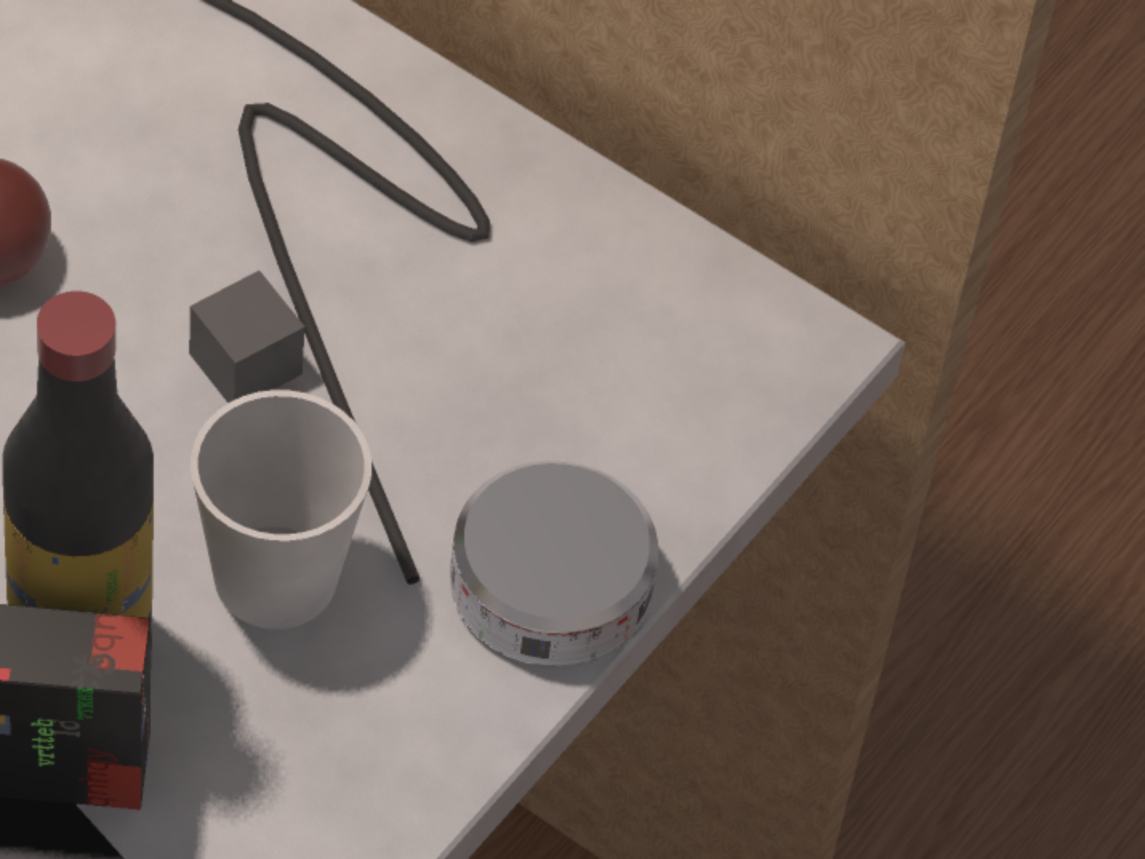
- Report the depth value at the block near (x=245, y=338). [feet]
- around 6.7 feet
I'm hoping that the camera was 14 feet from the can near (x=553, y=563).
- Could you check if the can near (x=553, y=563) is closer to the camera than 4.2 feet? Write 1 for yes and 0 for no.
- 0
